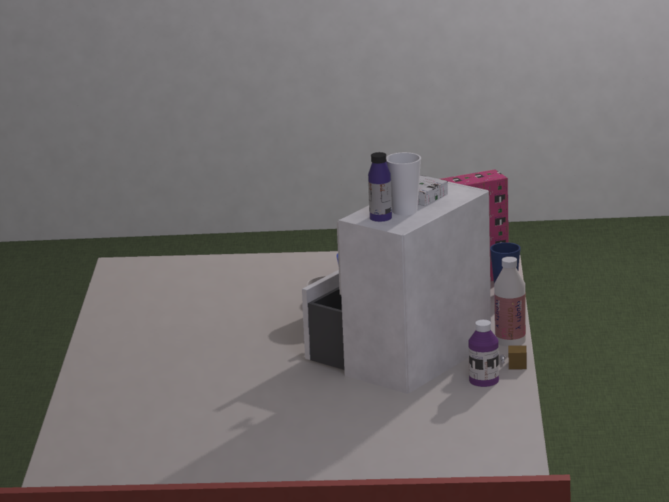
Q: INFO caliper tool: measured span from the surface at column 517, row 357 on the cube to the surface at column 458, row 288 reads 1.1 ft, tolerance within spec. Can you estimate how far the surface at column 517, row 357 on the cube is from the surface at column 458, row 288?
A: 1.1 ft.
